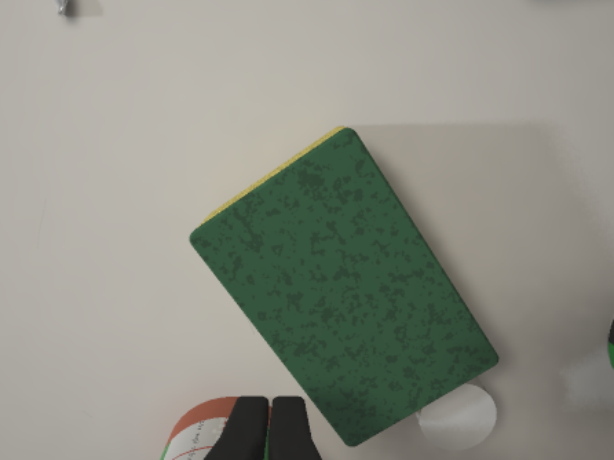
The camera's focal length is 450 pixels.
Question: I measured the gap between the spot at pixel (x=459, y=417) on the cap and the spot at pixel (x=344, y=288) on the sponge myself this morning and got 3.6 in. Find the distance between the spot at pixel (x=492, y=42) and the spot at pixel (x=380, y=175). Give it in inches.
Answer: about 3.2 in

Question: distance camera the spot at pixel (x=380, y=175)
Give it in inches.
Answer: about 6.2 in

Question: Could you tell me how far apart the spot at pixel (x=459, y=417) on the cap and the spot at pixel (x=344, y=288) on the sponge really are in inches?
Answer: 3.6 in

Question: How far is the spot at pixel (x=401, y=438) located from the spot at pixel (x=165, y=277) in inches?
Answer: about 5.6 in

